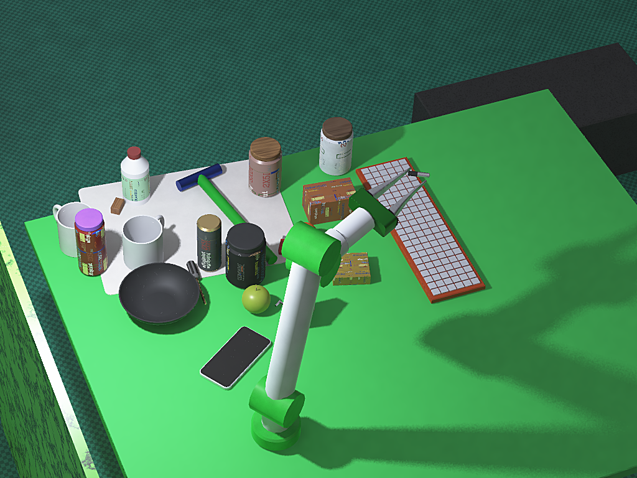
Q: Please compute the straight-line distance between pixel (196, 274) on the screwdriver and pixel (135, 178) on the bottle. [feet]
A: About 0.9 ft.
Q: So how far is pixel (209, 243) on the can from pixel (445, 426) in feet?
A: About 2.1 ft, straight-line.
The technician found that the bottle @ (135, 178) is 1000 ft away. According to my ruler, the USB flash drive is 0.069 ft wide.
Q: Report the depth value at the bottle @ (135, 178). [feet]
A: It looks closer to 11.7 ft, so I'd double-check that 1000 ft.
